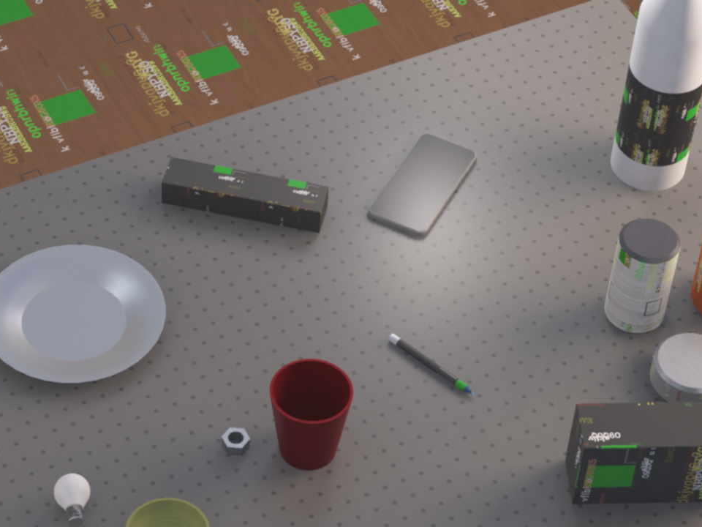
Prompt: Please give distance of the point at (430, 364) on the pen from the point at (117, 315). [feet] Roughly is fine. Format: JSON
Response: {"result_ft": 1}

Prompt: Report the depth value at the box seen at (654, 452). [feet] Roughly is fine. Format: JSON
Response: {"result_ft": 7}

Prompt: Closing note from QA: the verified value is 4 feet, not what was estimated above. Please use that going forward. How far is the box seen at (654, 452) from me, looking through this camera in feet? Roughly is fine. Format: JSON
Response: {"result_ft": 4}

